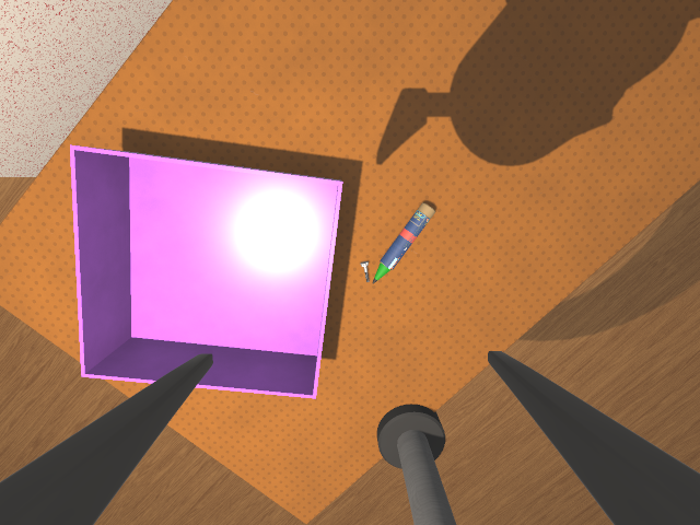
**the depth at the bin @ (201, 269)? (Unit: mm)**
Maybe 420 mm.

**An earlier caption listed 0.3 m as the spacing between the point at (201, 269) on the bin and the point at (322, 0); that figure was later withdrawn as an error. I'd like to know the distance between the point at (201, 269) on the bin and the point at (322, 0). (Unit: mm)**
That's roughly 317 mm.

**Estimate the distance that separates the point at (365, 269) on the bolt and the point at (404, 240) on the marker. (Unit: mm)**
I'd say 58 mm.

